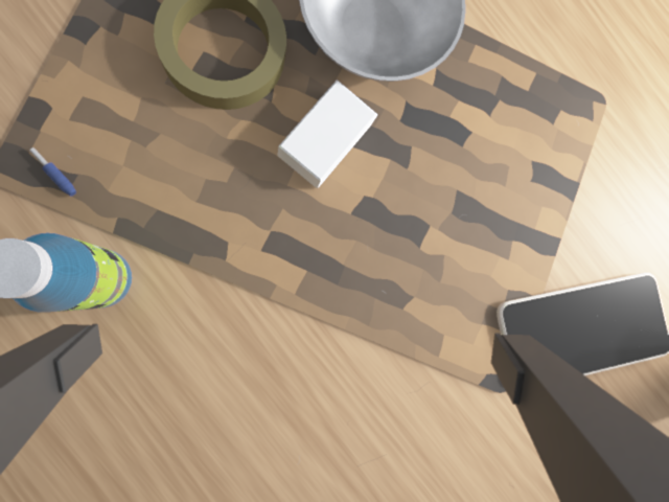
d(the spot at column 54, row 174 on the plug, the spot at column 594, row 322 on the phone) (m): 0.47
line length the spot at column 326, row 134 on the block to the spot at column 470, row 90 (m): 0.153
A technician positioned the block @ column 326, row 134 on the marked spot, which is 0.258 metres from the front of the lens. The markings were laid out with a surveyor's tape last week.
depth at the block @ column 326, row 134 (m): 0.258
